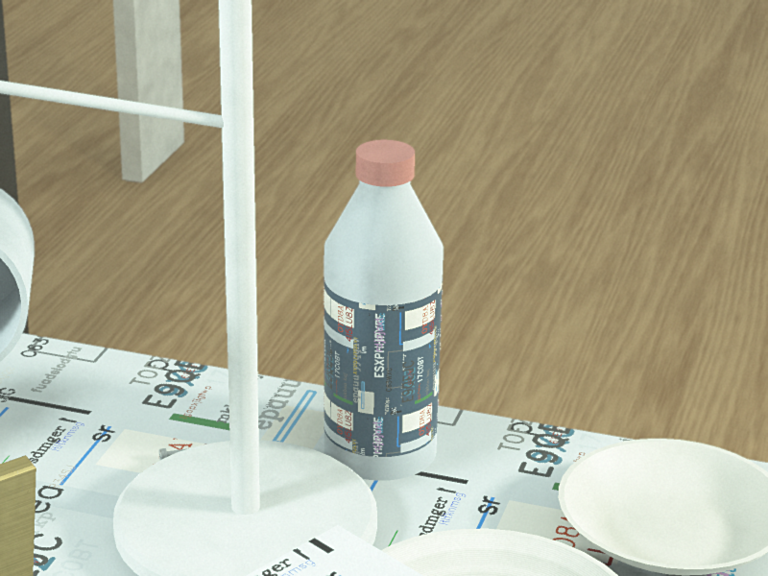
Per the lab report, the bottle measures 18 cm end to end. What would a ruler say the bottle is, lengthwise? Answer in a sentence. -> The true length of the bottle, not its pixel size, is 18 cm.
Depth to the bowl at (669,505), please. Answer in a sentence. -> The distance from the camera to the bowl at (669,505) is 97.3 cm.
